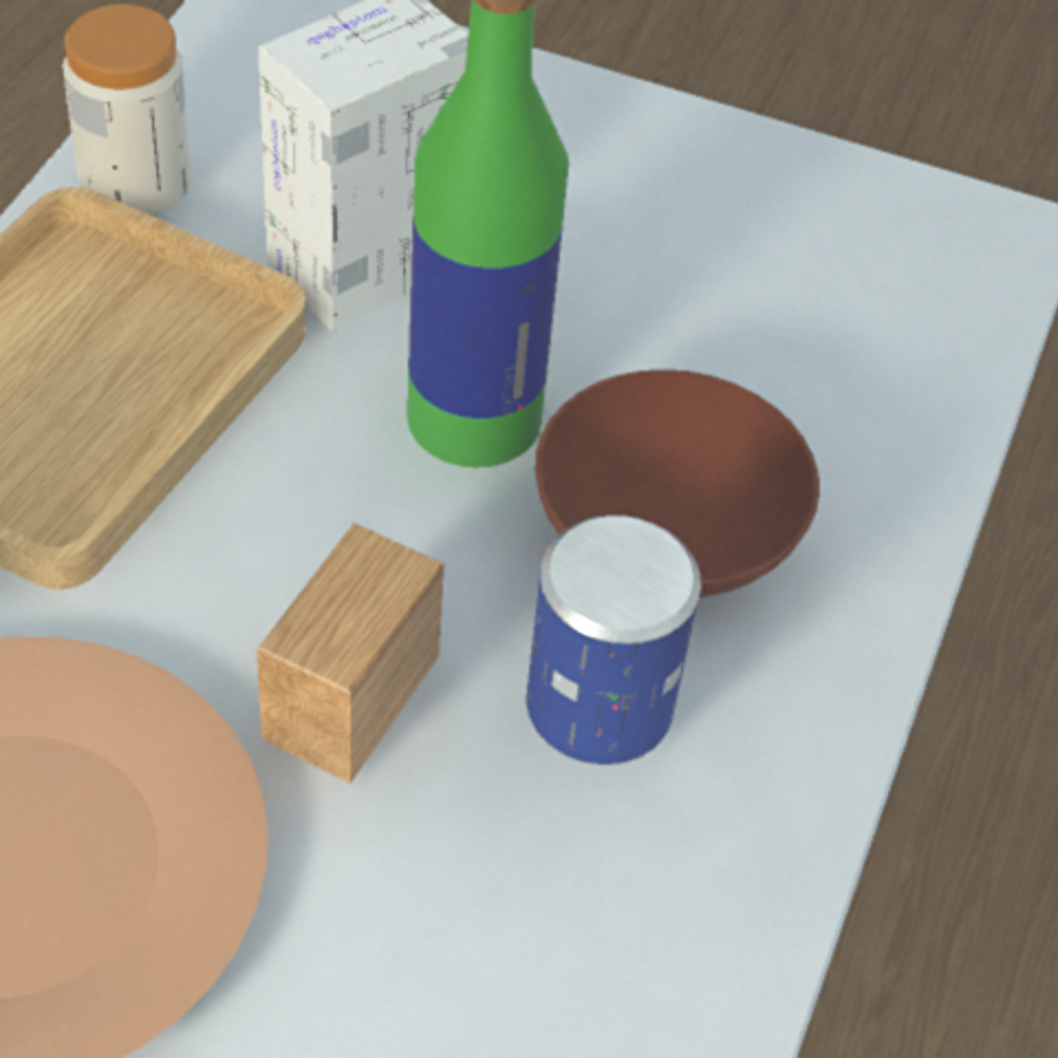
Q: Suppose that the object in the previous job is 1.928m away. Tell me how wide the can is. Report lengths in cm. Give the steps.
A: Distance ≈ 95.7 cm
Endpoints: (534, 625), (685, 655)
Span in pixels = √((685 - 534)² + (655 - 625)²) = 154 px
Focal length ≈ 2060 px
True span = distance × span in pixels / focal length = 95.7 × 154 / 2060 = 7.2 cm
